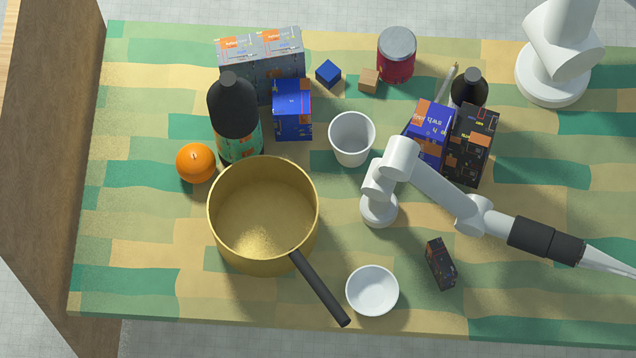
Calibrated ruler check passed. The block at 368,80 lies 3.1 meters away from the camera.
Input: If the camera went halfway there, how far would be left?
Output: 1.55 meters.
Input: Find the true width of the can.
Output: 0.09 meters.
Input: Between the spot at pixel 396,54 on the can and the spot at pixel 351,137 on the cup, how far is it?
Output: 0.23 meters.
